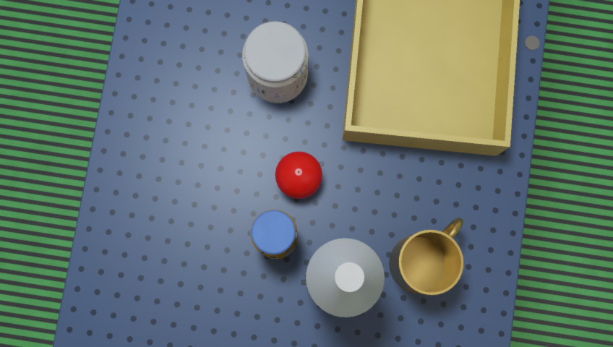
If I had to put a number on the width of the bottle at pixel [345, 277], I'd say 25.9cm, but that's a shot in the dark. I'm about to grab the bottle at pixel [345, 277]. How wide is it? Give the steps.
Depth ≈ 85.7 cm
Edges: (310, 295), (380, 260)
Apparent size = √((380 − 310)² + (295 − 260)²) = 78 px
Focal length ≈ 770 px
True size = depth × apparent size / focal length = 85.7 × 78 / 770 = 8.7 cm
